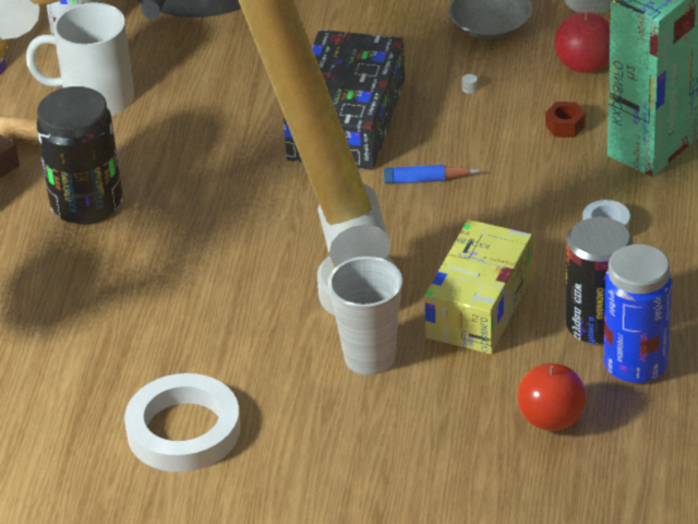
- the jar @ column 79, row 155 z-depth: 2.7 metres
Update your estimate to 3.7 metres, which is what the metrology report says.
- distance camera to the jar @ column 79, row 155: 3.7 metres
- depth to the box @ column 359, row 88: 3.9 metres
